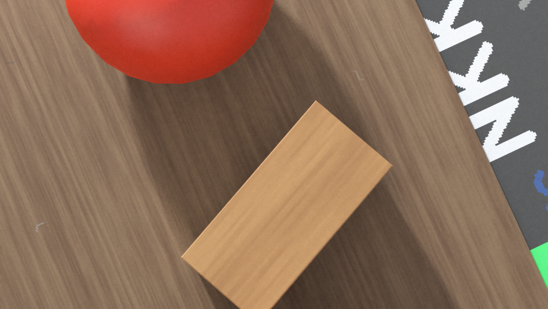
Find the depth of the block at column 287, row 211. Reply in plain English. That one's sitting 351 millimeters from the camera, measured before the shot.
The depth of the block at column 287, row 211 is 351 millimeters.
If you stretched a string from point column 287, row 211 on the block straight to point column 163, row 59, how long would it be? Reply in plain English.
The 3D distance between point column 287, row 211 on the block and point column 163, row 59 comes to 58 millimeters.
